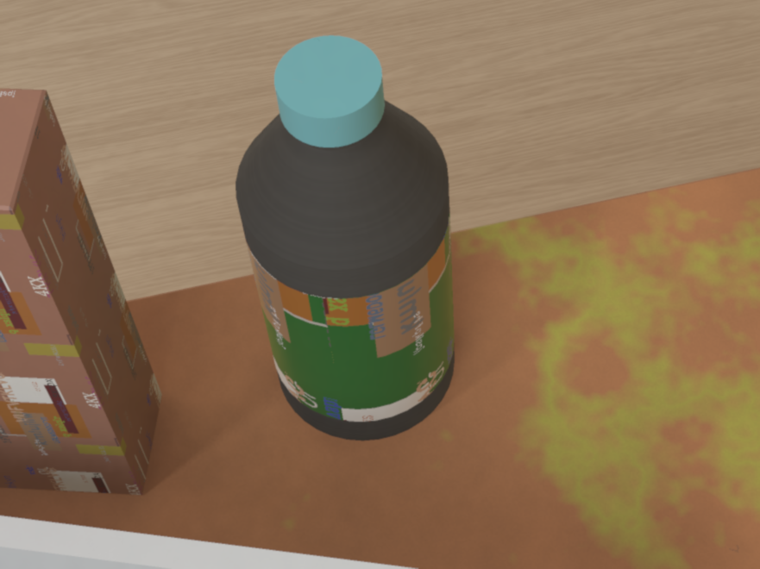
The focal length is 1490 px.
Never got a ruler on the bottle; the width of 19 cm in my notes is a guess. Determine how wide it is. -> 6 cm.
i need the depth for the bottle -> 43 cm.
